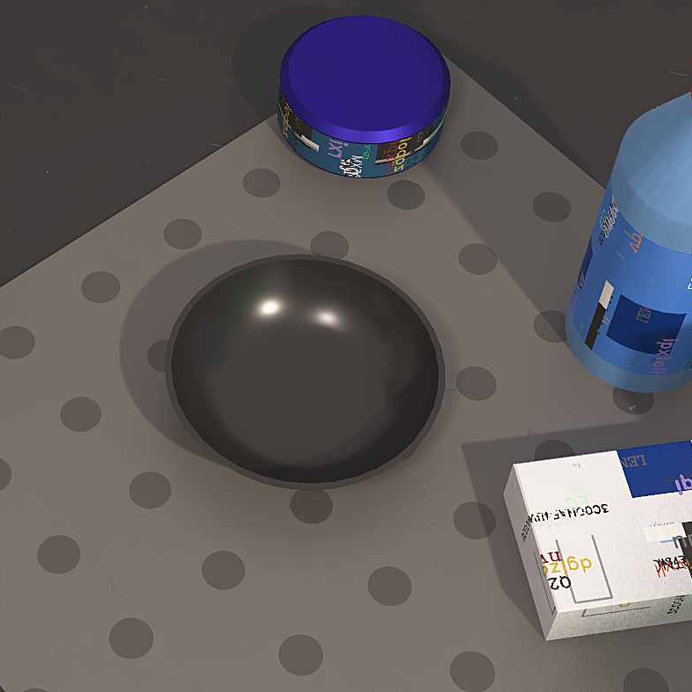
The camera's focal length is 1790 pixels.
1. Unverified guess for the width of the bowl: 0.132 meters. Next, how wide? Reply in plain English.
0.124 meters
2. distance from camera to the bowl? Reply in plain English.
Roughly 0.826 meters from the viewpoint.
